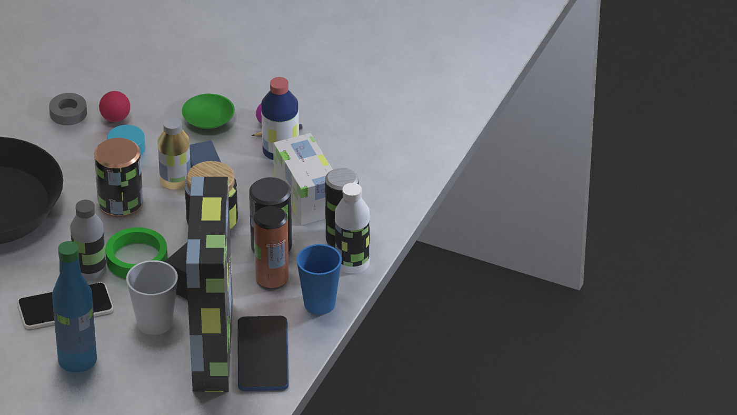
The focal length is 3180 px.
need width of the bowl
0.09m
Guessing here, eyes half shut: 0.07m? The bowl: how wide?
0.09m
